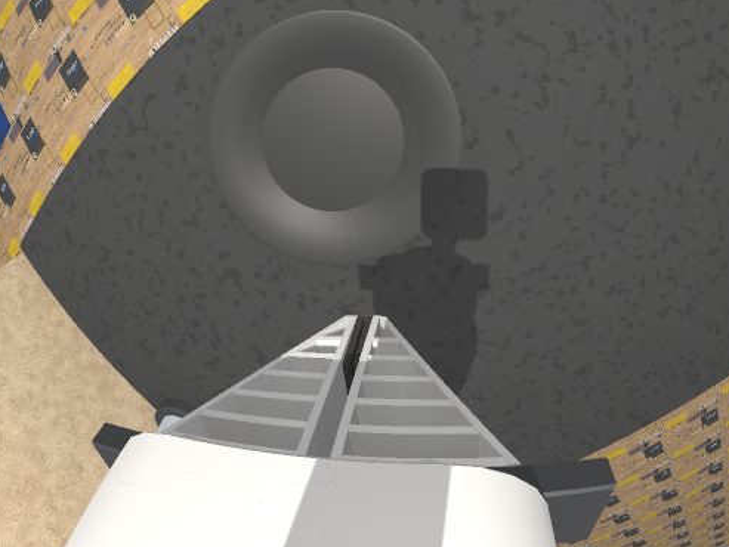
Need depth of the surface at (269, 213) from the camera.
about 35.6 cm
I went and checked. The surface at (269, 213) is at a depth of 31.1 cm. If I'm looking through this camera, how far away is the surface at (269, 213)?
31.1 cm
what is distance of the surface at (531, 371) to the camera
about 36.8 cm
